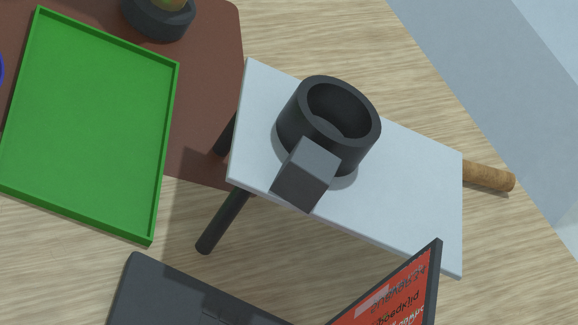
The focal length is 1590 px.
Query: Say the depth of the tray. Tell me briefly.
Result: Maybe 1.69 m.
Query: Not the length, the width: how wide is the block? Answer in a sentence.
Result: I'd put it at 0.05 m.
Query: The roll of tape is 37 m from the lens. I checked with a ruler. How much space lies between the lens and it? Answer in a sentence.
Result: It looks closer to 1.68 m, so I'd double-check that 37 m.
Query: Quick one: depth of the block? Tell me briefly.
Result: Depth: 1.55 m.
